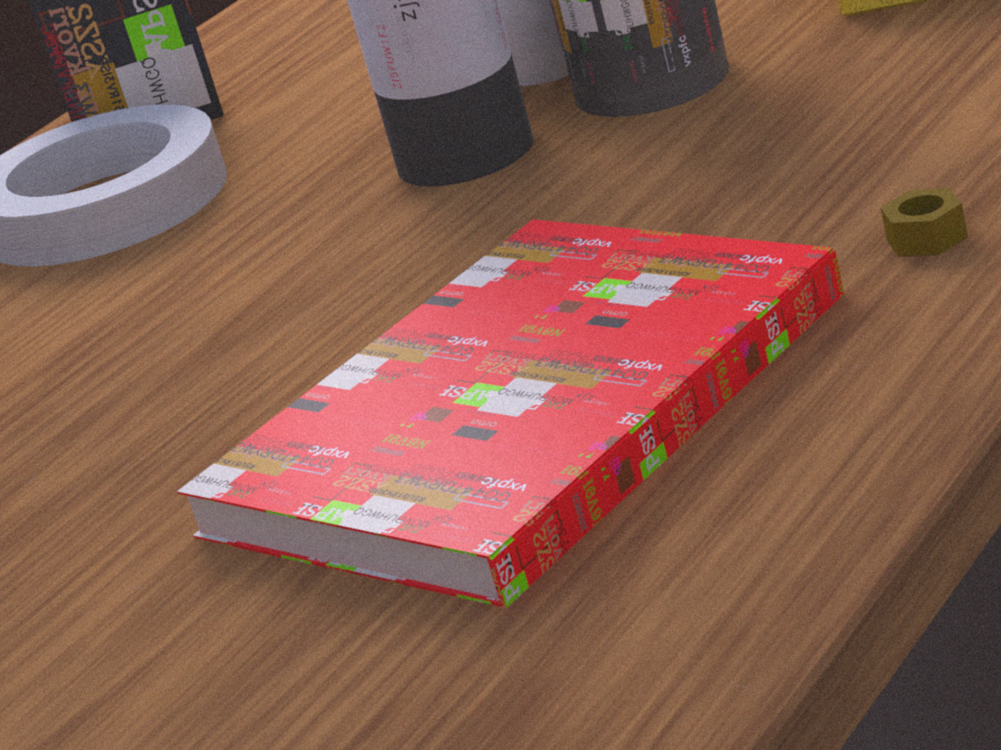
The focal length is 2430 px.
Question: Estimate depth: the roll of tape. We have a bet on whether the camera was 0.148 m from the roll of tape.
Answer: 1.03 m

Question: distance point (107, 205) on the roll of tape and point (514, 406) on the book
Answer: 0.312 m

